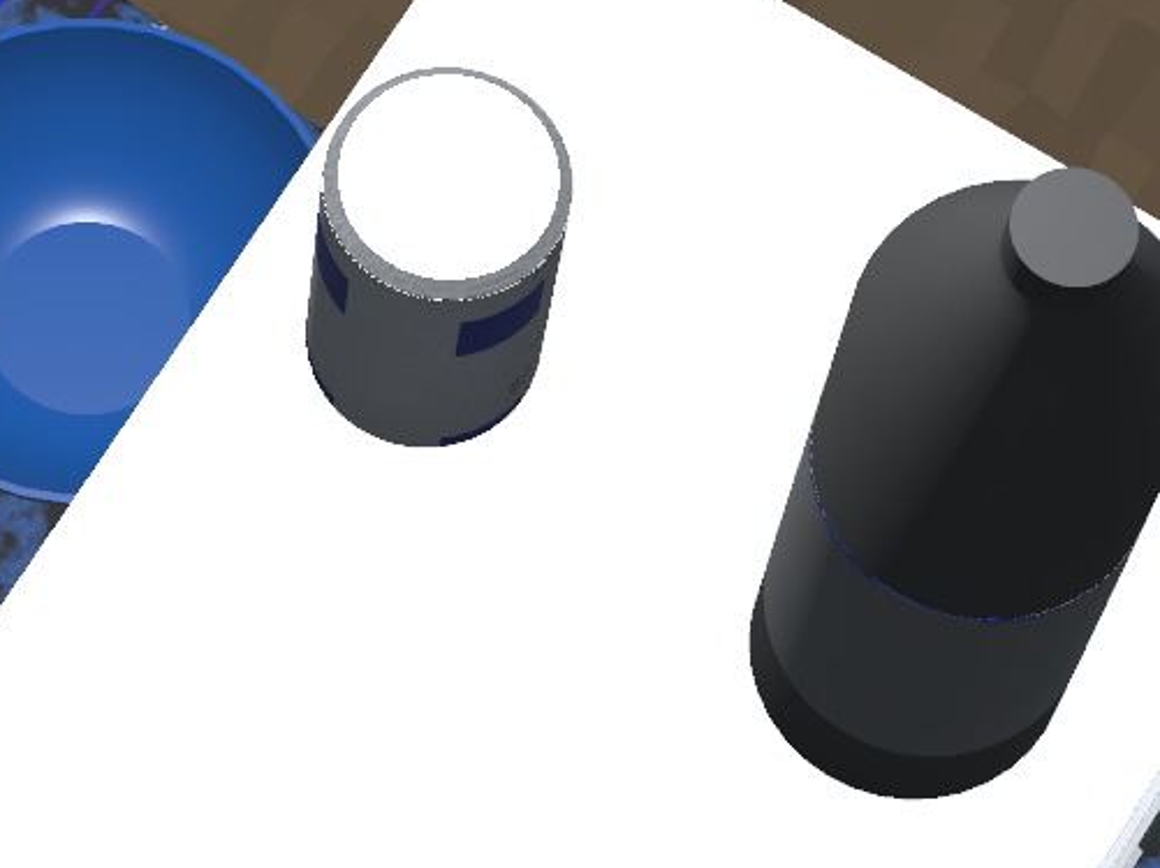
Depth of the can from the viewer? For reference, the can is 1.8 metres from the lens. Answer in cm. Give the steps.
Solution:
Depth = 180.0 cm (from the question)
Answer: 180.0 cm
